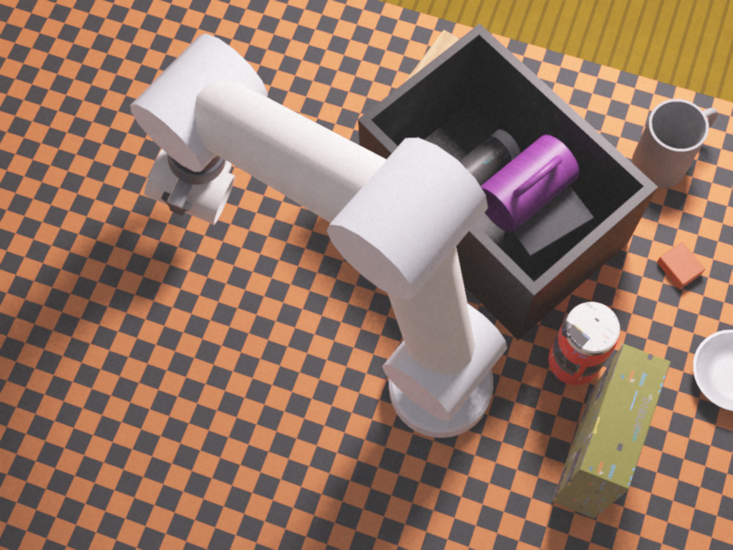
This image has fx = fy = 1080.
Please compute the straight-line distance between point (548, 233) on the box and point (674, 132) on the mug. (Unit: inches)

Looks like 10.3 in.

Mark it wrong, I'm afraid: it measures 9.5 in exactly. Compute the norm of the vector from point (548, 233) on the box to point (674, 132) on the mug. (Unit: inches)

According to the information above, 9.5 in.

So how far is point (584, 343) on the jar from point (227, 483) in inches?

Straight line: 16.7 in.

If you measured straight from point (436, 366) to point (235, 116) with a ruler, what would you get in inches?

It comes to 12.3 in.

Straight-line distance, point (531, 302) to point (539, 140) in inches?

I get 7.5 in.

